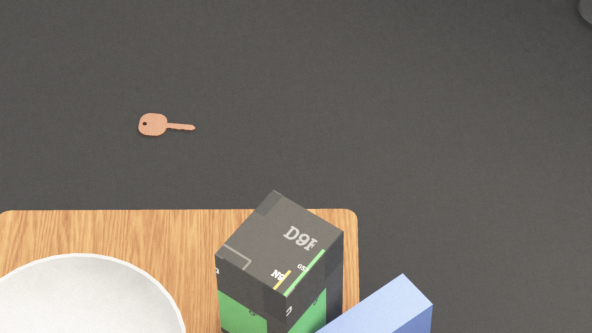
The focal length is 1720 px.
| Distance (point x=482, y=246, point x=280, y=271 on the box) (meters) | 0.24 |
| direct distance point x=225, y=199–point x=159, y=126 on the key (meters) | 0.1 |
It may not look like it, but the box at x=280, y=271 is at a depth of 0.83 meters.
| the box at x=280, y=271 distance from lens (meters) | 0.83 |
